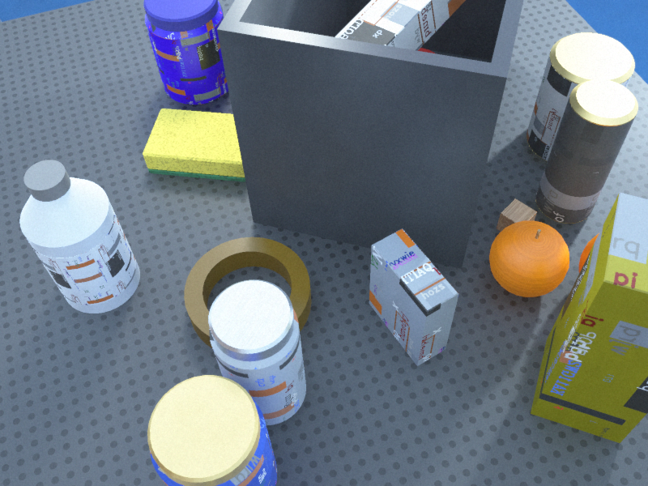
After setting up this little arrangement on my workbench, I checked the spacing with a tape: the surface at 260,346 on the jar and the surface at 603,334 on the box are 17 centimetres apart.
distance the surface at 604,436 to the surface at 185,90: 42 centimetres.
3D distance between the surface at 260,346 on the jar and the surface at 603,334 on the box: 17 centimetres.
